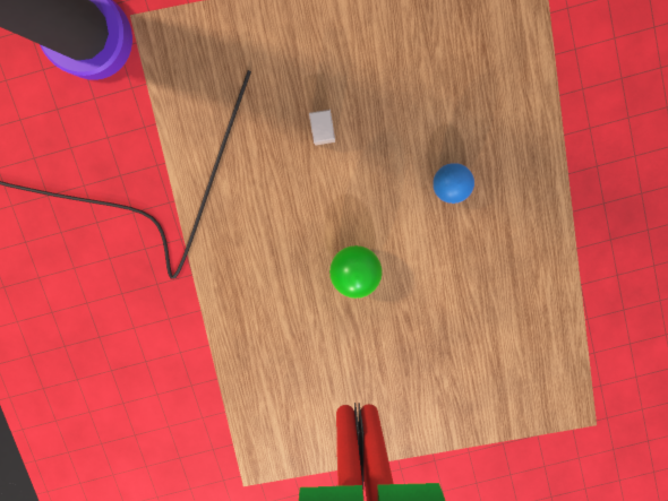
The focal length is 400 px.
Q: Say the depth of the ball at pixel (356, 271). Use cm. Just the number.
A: 40.3
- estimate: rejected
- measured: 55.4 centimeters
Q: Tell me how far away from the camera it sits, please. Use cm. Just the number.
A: 55.4
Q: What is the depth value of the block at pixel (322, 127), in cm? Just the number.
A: 55.2
